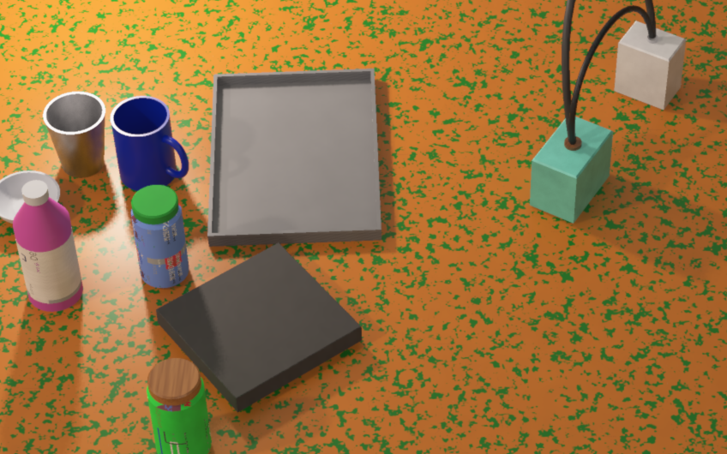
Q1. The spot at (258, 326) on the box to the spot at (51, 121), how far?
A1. Approx. 0.42 m.

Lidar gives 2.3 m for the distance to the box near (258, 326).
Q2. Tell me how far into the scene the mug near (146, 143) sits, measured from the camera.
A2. Approx. 2.43 m.

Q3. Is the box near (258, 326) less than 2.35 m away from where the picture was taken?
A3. Yep.

